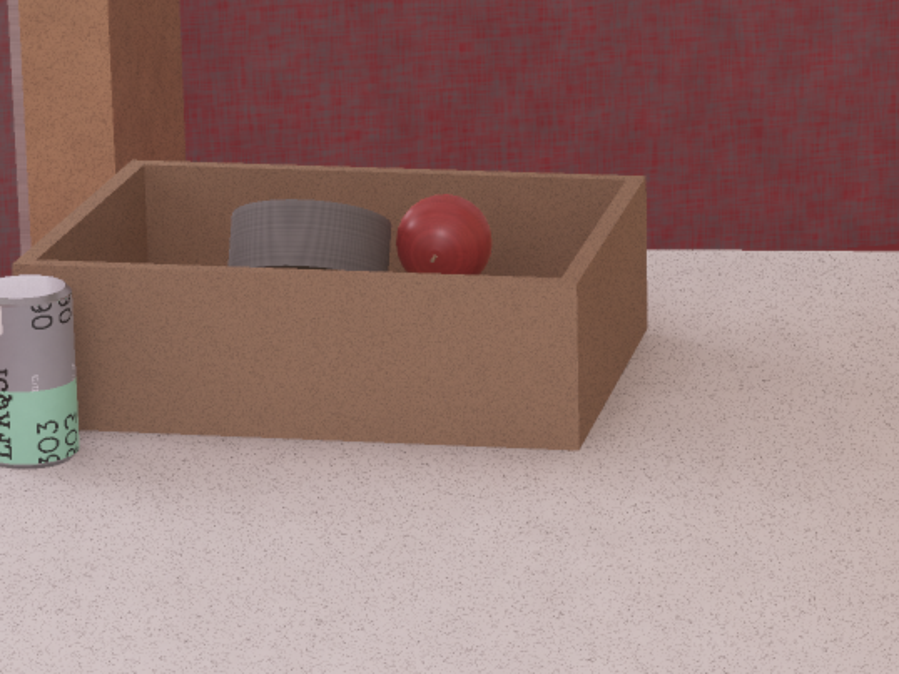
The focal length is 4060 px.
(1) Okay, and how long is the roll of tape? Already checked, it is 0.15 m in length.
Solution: 0.15 m
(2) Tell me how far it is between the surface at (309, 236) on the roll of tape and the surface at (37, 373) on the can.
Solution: 0.29 m
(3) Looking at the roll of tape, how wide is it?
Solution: 0.07 m
